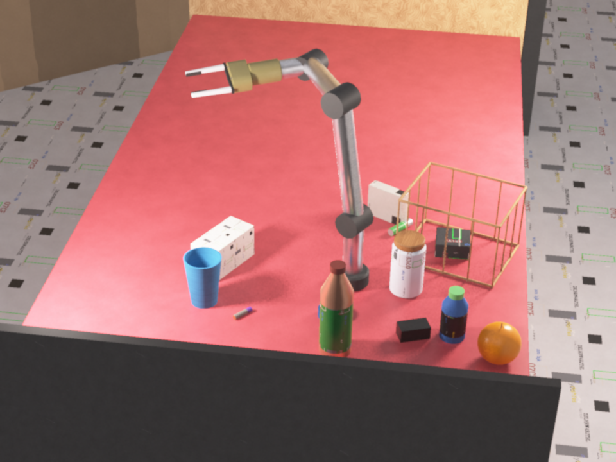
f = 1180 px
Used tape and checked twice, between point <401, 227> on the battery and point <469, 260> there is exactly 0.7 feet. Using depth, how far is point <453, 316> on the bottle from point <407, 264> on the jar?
The direct distance between point <453, 316> on the bottle and point <407, 264> on the jar works out to 0.5 feet.
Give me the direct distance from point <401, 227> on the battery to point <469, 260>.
A straight line from point <401, 227> on the battery to point <469, 260> would be 0.7 feet long.
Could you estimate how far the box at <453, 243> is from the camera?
The depth of the box at <453, 243> is 7.9 feet.
